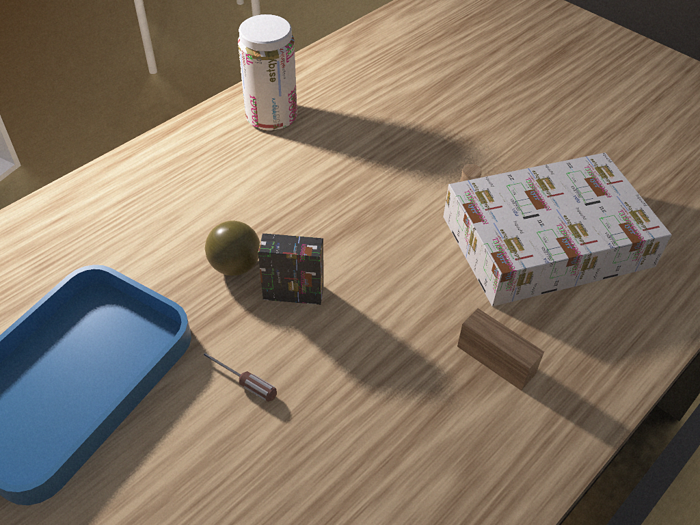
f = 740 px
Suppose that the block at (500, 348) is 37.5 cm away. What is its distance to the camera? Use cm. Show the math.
Distance = 37.5 cm, as given
Answer: 37.5 cm
